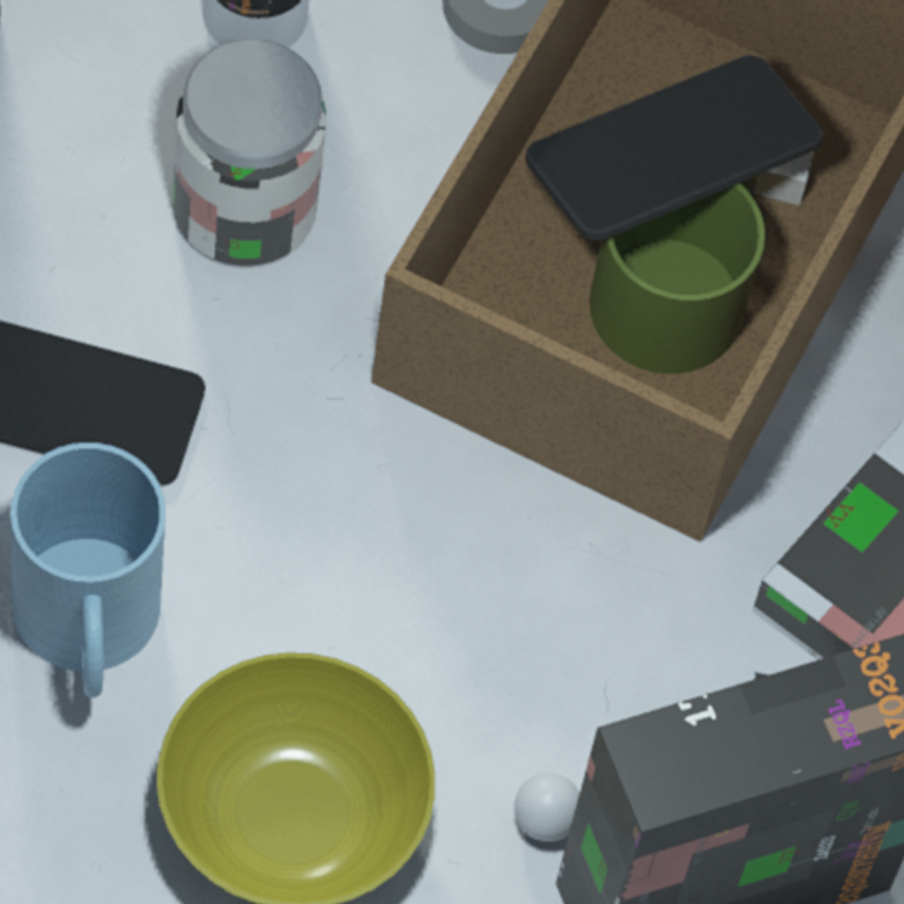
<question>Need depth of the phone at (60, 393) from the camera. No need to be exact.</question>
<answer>2.5m</answer>
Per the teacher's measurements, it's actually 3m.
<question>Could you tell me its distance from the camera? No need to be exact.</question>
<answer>3m</answer>
